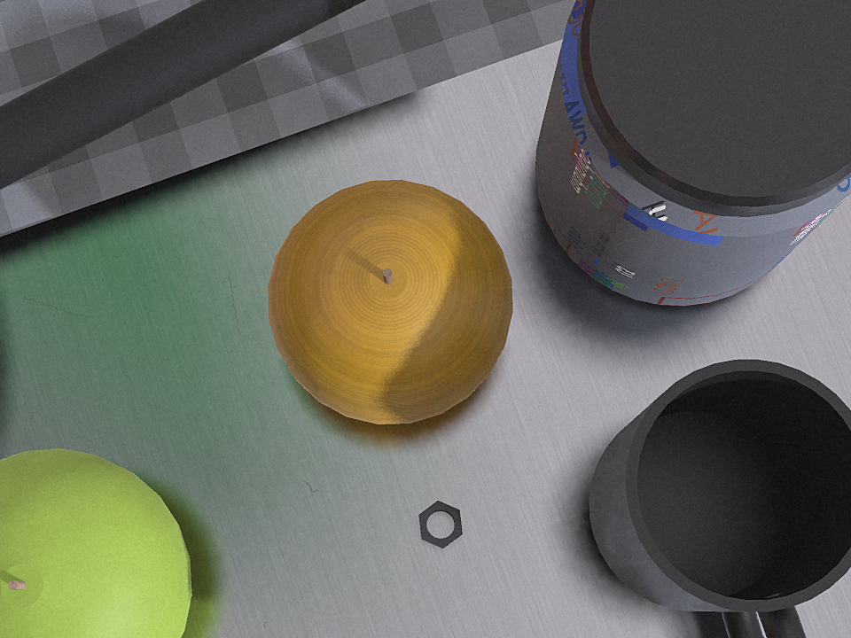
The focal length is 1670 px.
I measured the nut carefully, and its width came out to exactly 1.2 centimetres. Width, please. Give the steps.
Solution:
Physical span ≈ 1.2 cm (as stated)
There's nothing to calculate: the width is 1.2 cm.
